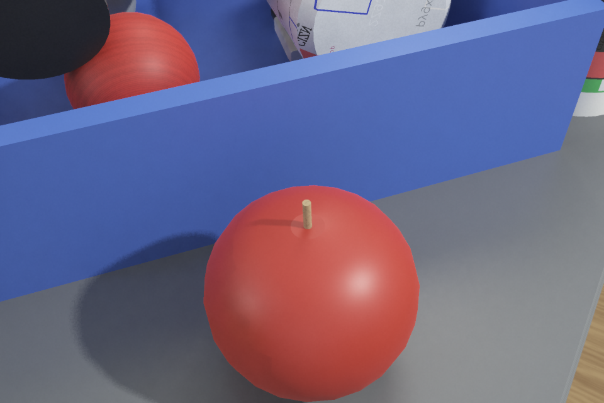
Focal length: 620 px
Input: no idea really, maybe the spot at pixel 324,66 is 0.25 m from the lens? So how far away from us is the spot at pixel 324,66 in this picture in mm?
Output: 223
